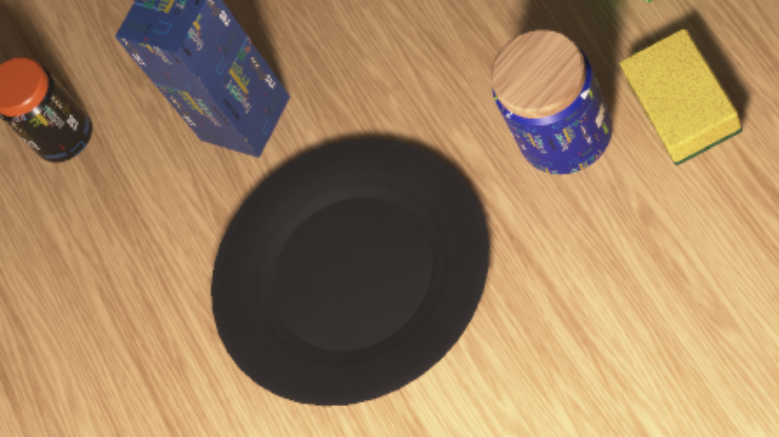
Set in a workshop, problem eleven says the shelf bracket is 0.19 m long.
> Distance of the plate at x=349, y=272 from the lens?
1.71 m
